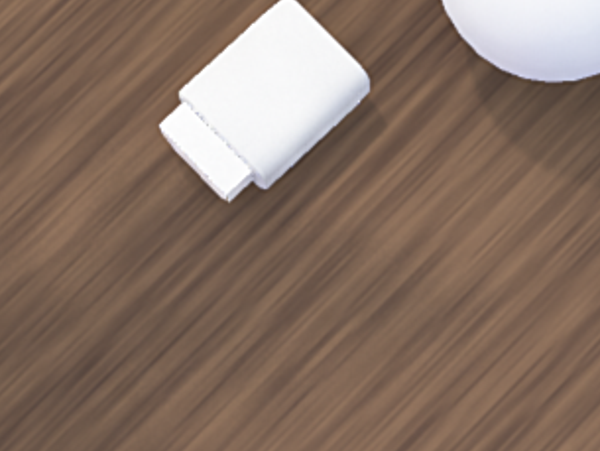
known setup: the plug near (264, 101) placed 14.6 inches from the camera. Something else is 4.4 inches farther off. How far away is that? 19 inches
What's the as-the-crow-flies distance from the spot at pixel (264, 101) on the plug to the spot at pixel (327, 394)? approx. 2.7 inches
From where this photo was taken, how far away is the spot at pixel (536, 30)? approx. 13.6 inches
